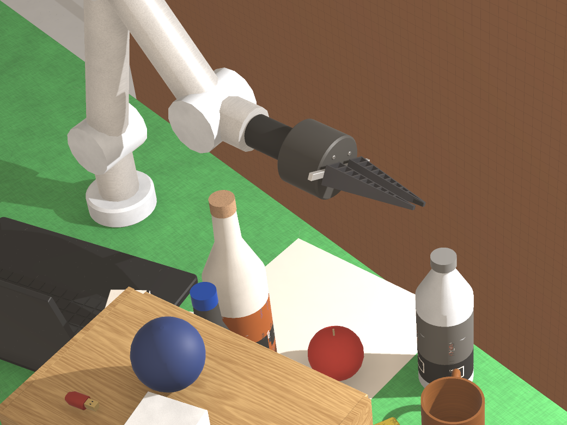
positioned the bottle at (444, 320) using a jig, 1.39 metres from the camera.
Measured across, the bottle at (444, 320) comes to 0.06 metres.
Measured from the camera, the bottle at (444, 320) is 1.39 metres away.
